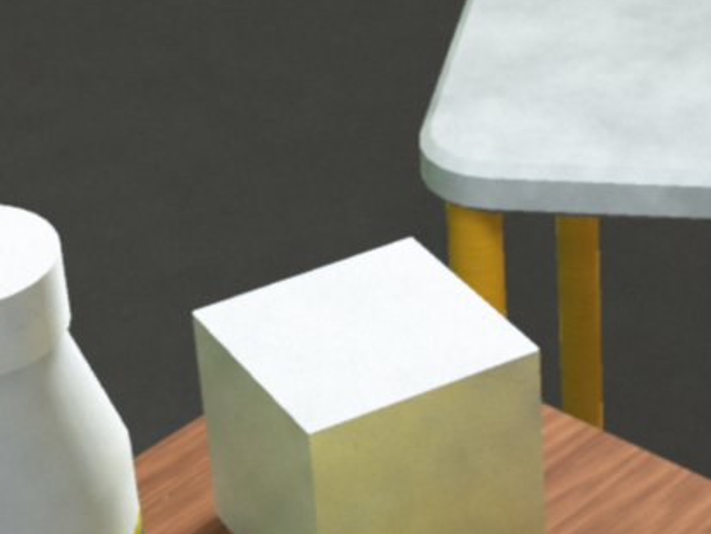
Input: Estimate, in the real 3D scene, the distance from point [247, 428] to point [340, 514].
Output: about 2.9 centimeters
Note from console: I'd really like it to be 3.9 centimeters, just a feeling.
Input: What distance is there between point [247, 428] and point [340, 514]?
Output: about 2.9 centimeters
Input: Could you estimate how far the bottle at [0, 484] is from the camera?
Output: about 42.1 centimeters
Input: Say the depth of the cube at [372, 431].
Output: about 51.4 centimeters
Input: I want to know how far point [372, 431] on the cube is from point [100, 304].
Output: about 165.6 centimeters
